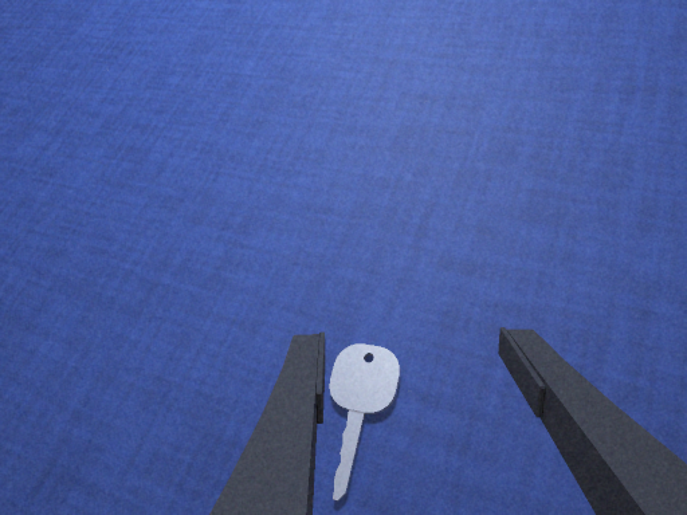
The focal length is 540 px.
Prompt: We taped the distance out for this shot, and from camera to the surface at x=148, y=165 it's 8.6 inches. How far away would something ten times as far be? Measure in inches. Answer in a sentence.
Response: It works out to 86 inches.

